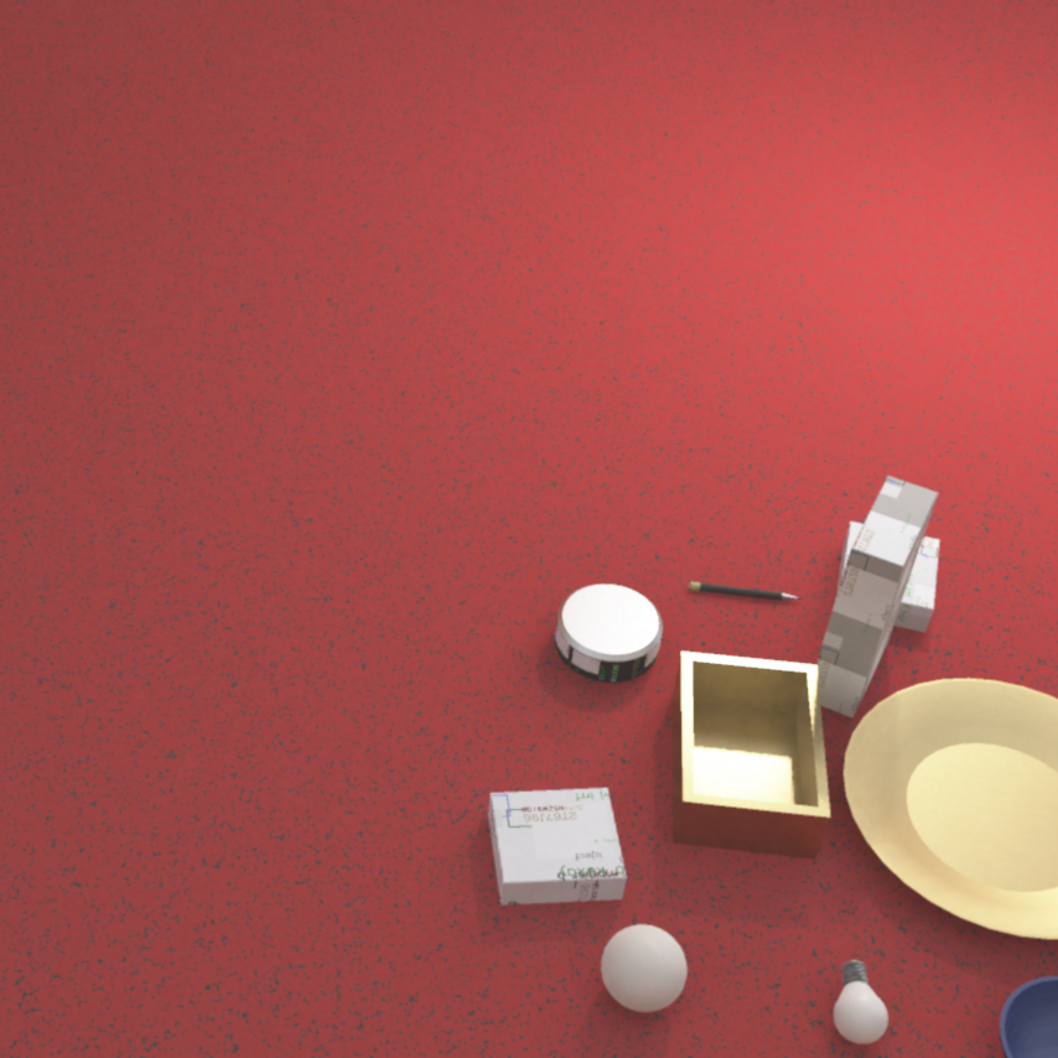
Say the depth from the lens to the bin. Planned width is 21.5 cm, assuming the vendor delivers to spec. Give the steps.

Real span: about 11.1 cm
Edges: (673, 755), (824, 755)
Span in the image = 824 - 673 = 151 px
Focal length: about 1640 px
Depth = focal length * real span / span in the image = 1640 * 11.1 / 151 = 120.6 cm
